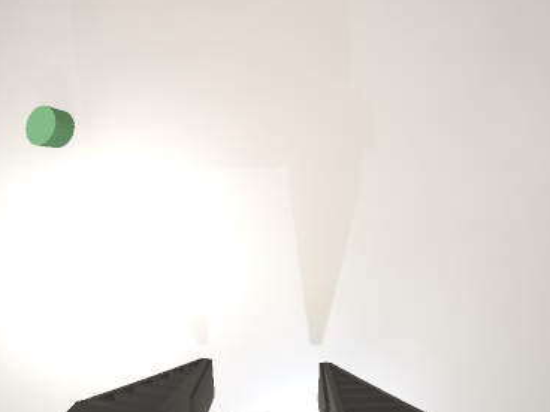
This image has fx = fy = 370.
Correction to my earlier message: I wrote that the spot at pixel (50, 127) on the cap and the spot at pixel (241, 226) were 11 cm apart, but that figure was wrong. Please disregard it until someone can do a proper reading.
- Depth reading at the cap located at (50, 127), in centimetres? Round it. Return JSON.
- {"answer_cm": 13}
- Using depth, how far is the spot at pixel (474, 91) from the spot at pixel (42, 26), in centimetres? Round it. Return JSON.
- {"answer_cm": 19}
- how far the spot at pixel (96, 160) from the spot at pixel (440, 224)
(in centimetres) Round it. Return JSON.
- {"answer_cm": 14}
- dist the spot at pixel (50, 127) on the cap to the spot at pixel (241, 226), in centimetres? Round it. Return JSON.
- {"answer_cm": 9}
